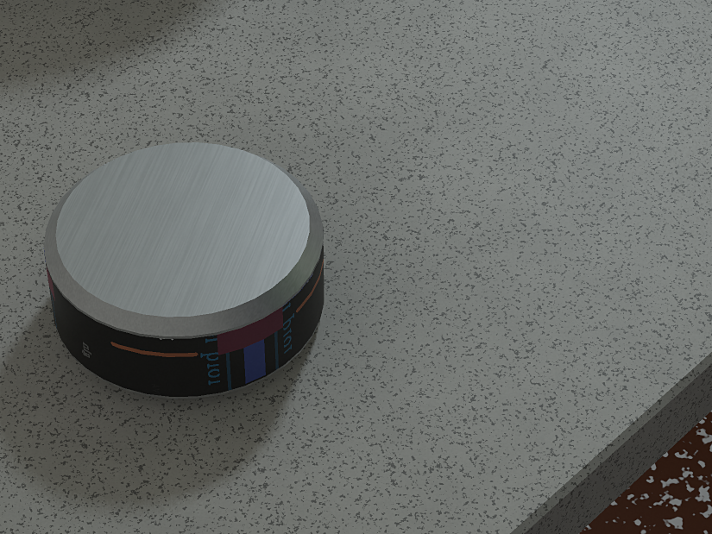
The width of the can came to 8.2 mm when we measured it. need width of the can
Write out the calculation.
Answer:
8.2 mm can't be right, so I'll go by the picture.
Distance: about 59.8 cm
Endpoints: (48, 272), (323, 268)
Apparent span = sqrt((323 - 48)^2 + (272 - 268)^2) = 275 px
Focal length: about 2000 px
Actual span = distance * apparent span / focal length = 59.8 * 275 / 2000 = 8.2 cm
